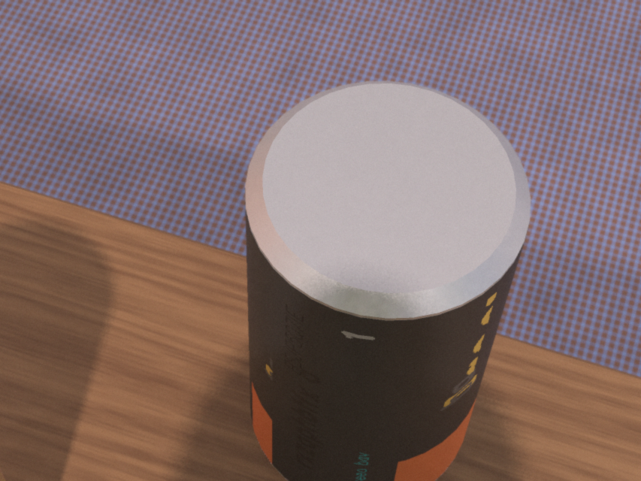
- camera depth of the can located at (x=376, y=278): 29 centimeters
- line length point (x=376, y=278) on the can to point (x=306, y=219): 2.2 centimeters
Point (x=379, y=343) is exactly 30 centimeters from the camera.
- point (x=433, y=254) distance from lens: 29.4 centimeters
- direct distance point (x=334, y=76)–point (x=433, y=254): 129.7 centimeters
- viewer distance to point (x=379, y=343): 30 centimeters
